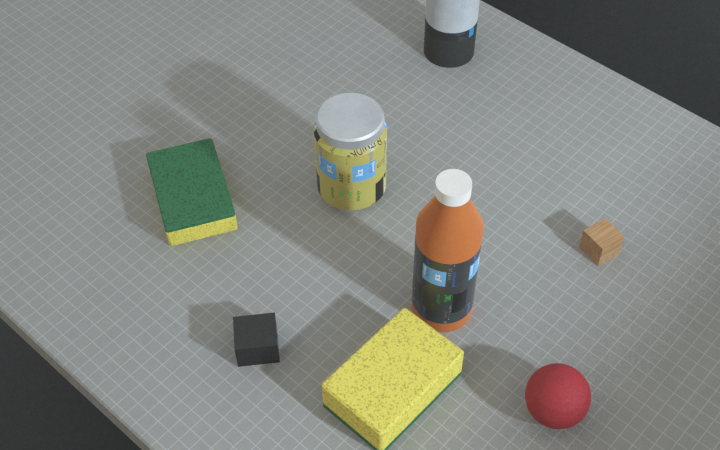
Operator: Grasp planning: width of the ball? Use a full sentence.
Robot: The span of the ball from edge to edge is 5.5 centimeters.
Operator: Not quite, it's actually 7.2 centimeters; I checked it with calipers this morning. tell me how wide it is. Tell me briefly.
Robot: The width across the ball works out to 7.2 centimeters.
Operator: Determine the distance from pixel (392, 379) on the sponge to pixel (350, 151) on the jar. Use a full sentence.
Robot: Measured in 3D, the distance from pixel (392, 379) on the sponge to pixel (350, 151) on the jar is 30.1 centimeters.
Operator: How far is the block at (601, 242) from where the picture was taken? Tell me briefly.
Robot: The depth of the block at (601, 242) is 127.7 centimeters.
